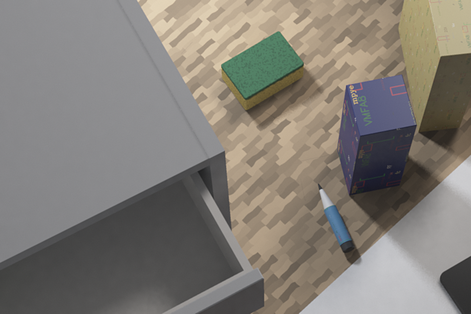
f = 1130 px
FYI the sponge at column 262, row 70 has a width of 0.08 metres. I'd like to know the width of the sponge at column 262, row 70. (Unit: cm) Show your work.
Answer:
Physical span = 8.0 cm, as given
No estimate is needed, so the answer is 8.0 cm.
